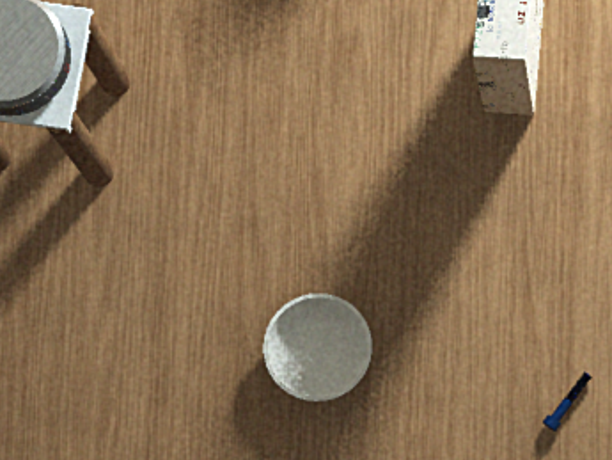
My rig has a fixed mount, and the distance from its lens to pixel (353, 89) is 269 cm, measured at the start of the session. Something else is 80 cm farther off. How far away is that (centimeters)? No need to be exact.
349 cm
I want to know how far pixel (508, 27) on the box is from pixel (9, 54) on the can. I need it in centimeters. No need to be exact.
36 cm
